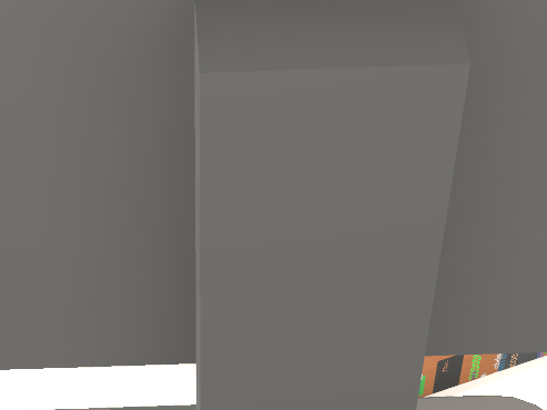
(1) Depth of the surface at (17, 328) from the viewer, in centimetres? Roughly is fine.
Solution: 44 cm
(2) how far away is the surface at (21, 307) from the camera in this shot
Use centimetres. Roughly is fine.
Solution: 44 cm
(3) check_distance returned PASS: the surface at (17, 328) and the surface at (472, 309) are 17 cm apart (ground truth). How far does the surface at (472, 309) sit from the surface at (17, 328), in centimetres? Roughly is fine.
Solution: 17 cm
